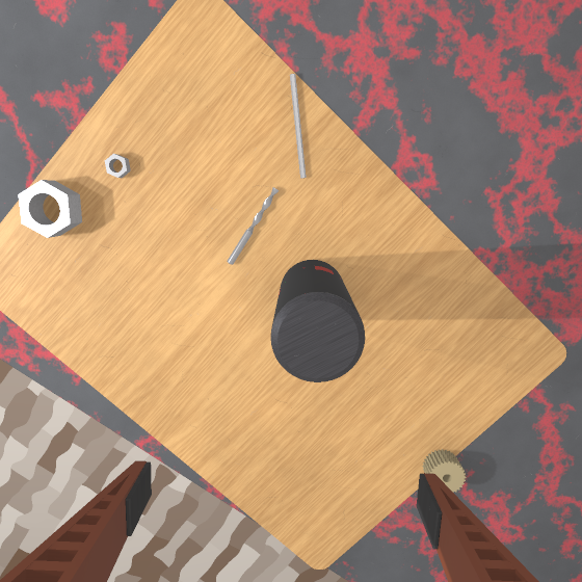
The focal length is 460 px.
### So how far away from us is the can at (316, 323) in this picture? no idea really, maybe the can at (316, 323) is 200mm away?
roughly 252mm

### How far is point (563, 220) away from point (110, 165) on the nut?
roughly 364mm

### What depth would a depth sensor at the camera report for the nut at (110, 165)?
roughly 361mm

